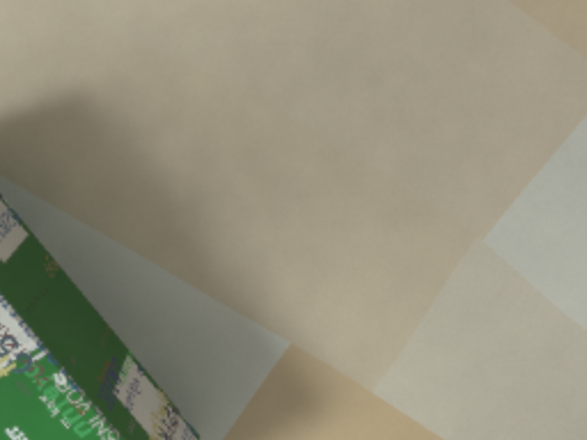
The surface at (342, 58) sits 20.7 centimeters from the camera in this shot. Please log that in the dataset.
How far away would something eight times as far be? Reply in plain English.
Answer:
Going by the figure you gave, it's 165.6 centimeters.
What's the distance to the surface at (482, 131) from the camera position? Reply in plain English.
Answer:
That's 21.3 centimeters.
